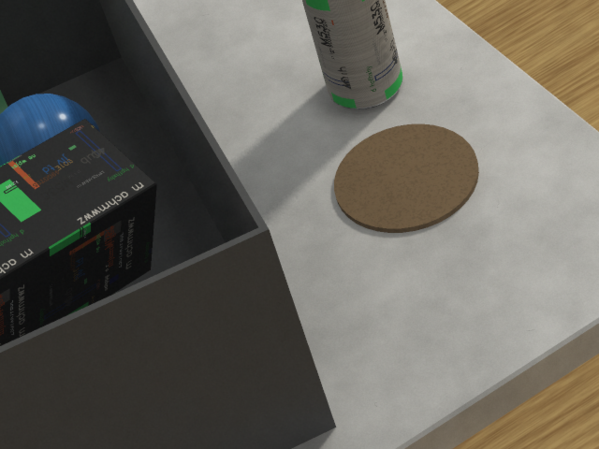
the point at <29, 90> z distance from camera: 1260 millimeters
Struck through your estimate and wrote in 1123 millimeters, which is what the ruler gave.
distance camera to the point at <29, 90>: 1123 millimeters
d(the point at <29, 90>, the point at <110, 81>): 54 millimeters
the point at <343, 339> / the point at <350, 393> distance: 38 millimeters
